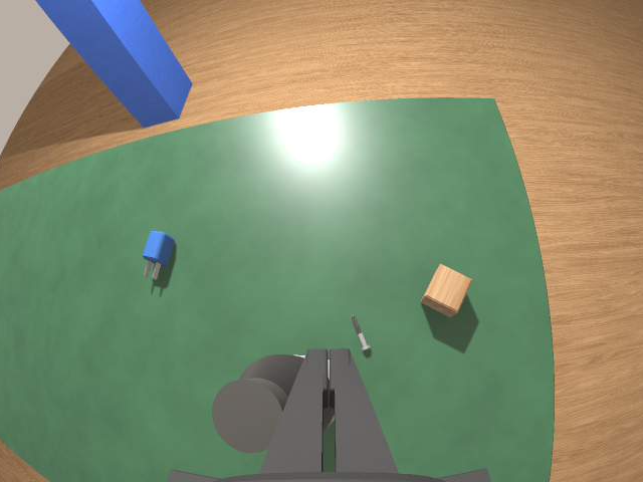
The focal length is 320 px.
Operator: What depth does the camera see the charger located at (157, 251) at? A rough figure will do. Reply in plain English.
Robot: The depth is 29cm.
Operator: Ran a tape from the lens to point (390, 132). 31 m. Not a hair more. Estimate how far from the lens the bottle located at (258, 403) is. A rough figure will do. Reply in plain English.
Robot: It's roughly 11cm from the lens.
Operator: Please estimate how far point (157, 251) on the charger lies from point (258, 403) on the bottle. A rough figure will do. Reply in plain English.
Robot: ~23cm
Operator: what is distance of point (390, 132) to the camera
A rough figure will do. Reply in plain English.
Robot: That 31 m doesn't fit this picture. I'd estimate 31cm.
